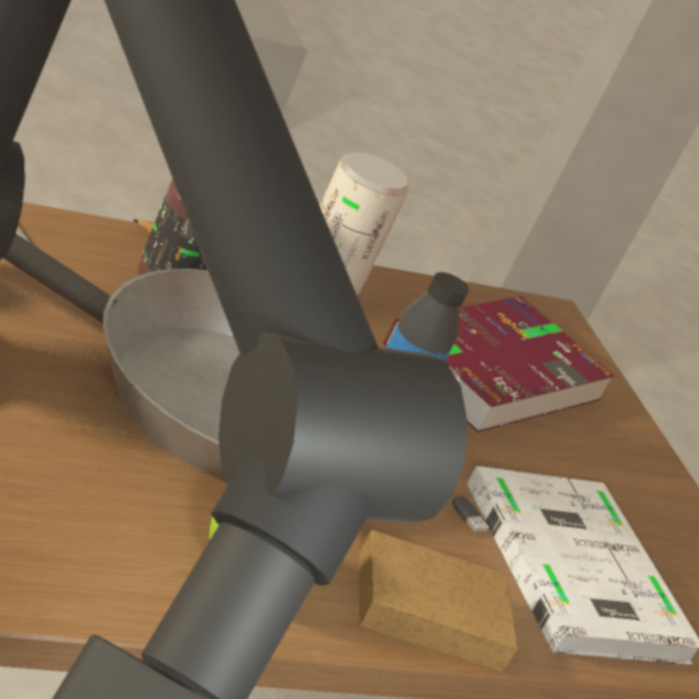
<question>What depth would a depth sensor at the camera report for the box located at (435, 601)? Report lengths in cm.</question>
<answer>111.2 centimeters</answer>
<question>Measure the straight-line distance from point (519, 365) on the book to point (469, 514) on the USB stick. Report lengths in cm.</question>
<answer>22 centimeters</answer>
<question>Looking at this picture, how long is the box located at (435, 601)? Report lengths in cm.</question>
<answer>11.2 centimeters</answer>
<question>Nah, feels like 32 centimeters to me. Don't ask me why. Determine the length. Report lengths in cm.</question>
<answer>11.2 centimeters</answer>
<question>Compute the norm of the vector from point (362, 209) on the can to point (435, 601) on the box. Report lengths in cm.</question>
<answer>41 centimeters</answer>
